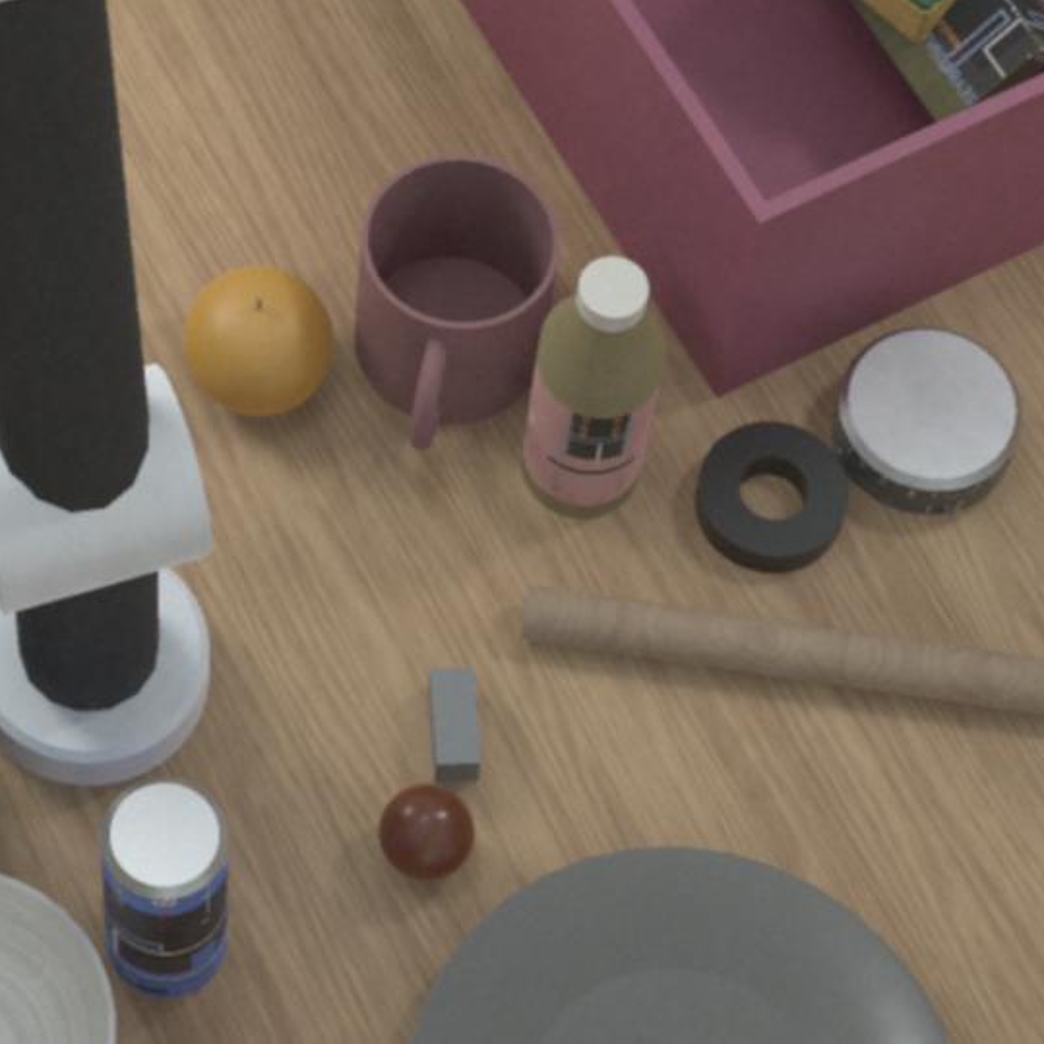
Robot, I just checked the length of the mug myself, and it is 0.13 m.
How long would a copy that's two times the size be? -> 0.26 m
